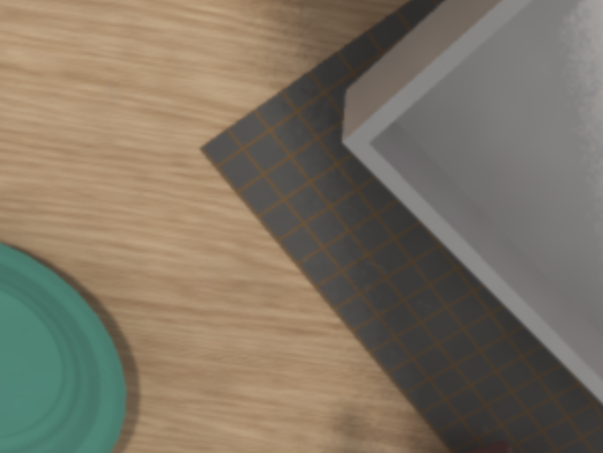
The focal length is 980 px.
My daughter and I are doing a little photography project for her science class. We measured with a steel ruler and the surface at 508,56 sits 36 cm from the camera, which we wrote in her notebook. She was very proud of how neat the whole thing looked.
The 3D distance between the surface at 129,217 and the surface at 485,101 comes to 15.1 cm.
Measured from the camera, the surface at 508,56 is 36 cm away.
